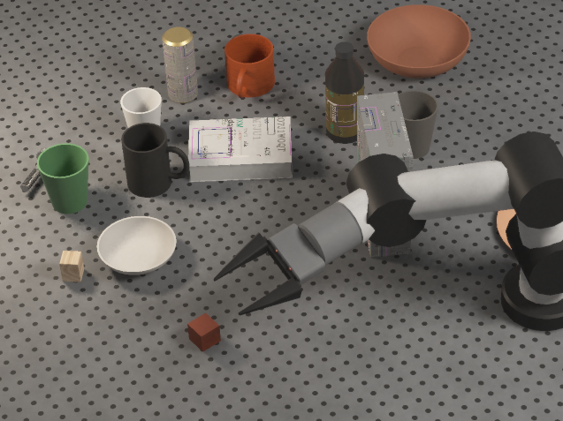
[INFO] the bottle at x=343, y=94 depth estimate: 2.77 m
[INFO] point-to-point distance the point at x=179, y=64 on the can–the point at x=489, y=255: 0.64 m
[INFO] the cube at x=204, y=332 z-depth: 2.5 m
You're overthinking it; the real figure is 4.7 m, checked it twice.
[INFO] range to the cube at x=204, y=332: 4.7 m
